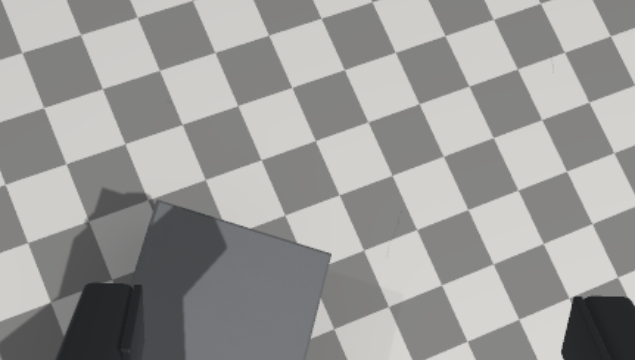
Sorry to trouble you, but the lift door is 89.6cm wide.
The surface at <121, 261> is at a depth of 29.2cm.
